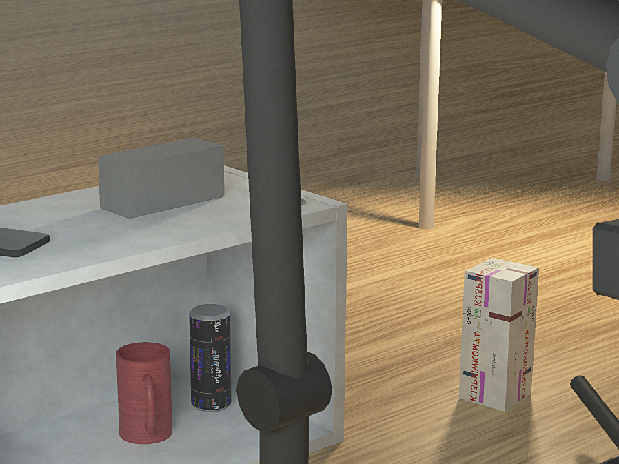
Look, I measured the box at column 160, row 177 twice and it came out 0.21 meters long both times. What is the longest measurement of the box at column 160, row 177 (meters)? 0.21 meters.
